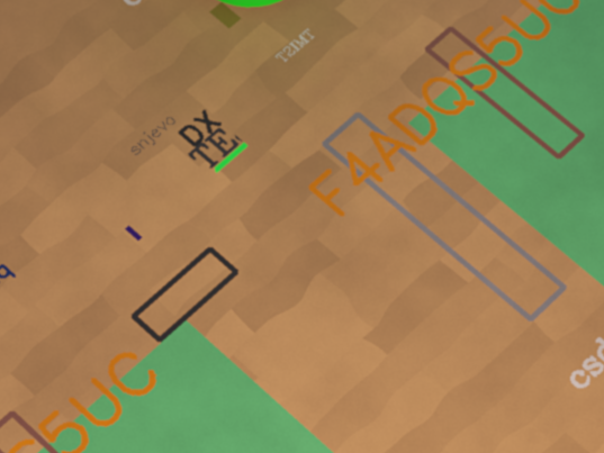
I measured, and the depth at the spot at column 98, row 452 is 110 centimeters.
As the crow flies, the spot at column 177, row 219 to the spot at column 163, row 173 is 2.5 centimeters.
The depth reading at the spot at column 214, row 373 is 112 centimeters.
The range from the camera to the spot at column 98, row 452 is 110 centimeters.
